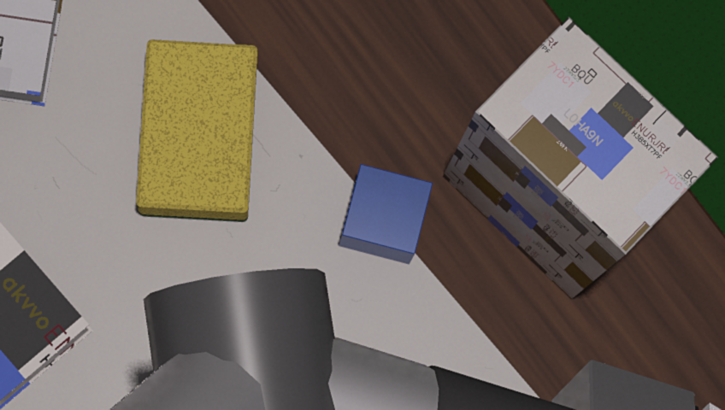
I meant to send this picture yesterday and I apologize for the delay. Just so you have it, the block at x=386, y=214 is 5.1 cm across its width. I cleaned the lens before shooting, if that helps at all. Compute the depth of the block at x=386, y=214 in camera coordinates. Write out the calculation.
Physical size = 5.1 cm (from the question)
Edge pixels: (350, 205), (422, 223)
Apparent size = sqrt((422 - 350)**2 + (223 - 205)**2) = 74 px
Focal length ~ 2190 px
Distance = focal length * physical size / apparent size = 2190 * 5.1 / 74 = 150.9 cm
